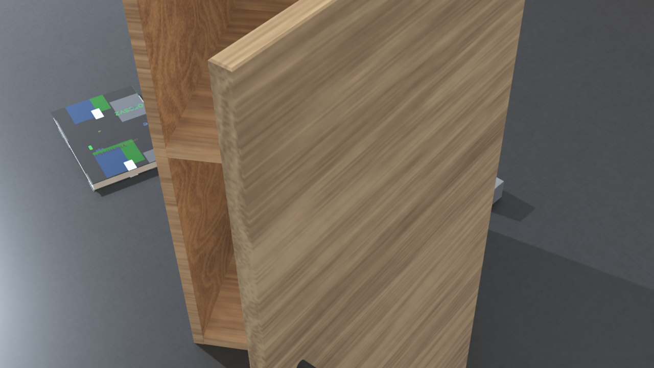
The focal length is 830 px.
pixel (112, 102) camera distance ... 123.9 centimeters
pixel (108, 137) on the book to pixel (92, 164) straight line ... 6 centimeters
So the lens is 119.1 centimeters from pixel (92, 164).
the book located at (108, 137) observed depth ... 123.7 centimeters
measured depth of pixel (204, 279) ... 94.5 centimeters
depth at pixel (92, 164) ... 119.1 centimeters
